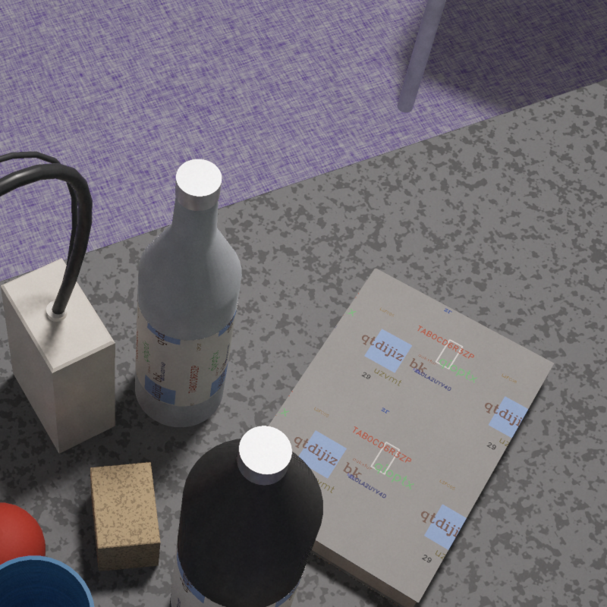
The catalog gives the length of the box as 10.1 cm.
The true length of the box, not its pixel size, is 10.1 cm.
